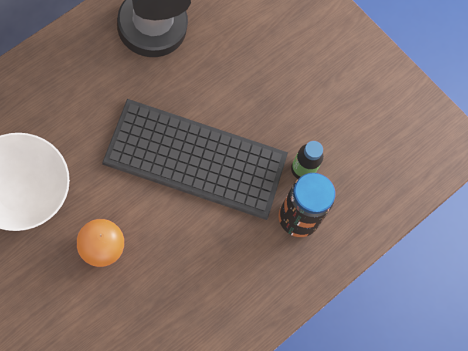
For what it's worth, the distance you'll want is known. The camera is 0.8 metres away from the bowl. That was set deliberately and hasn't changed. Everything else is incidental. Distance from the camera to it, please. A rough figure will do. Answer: 0.8 metres
